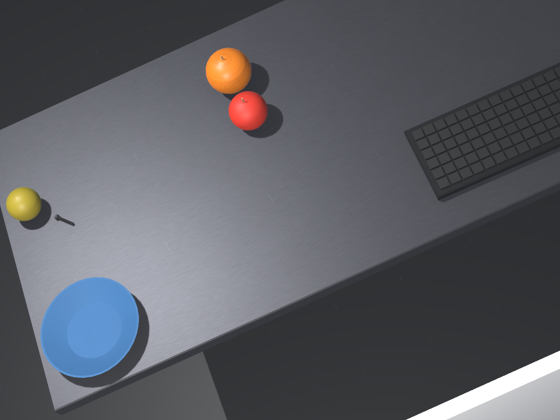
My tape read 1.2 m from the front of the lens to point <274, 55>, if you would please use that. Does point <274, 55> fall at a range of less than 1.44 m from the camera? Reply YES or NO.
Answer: YES
